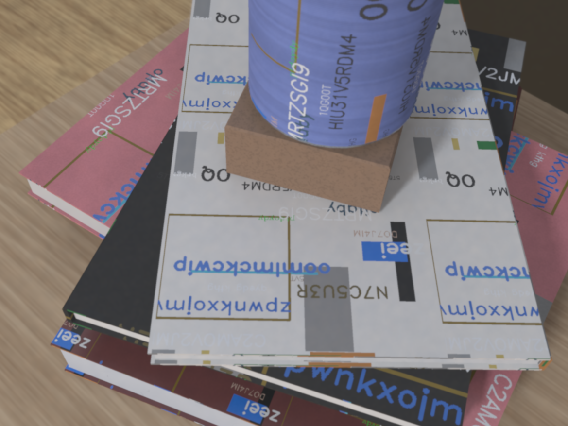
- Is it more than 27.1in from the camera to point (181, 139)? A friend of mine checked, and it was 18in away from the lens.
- no
